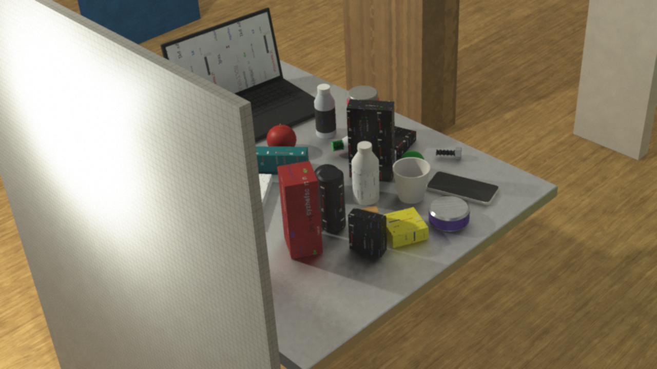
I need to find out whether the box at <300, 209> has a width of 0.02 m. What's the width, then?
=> around 0.07 m
